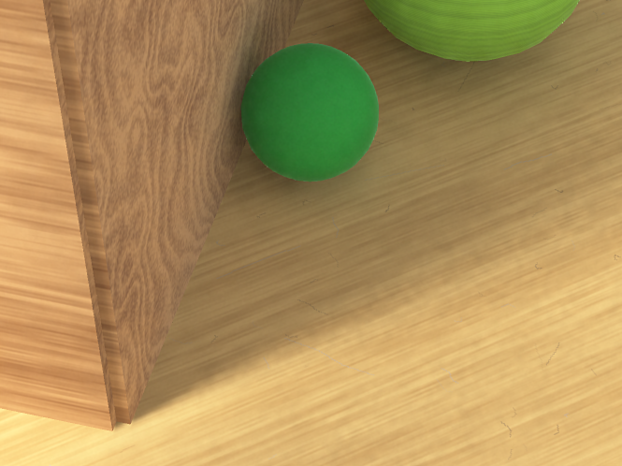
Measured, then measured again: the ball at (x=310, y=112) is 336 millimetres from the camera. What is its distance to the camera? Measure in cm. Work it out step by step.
Depth = 33.6 cm (as stated)
There's nothing to calculate: the depth is 33.6 cm.
